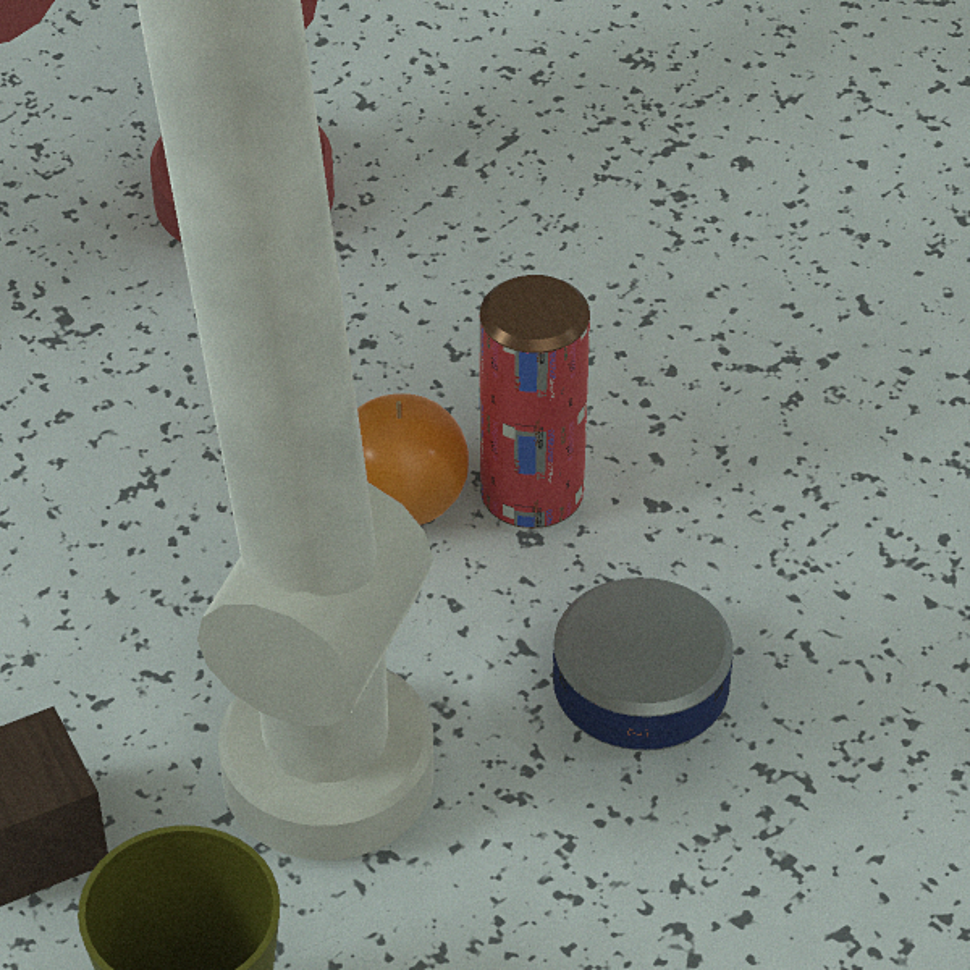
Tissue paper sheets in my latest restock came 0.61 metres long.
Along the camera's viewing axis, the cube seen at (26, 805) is 1.31 metres out.
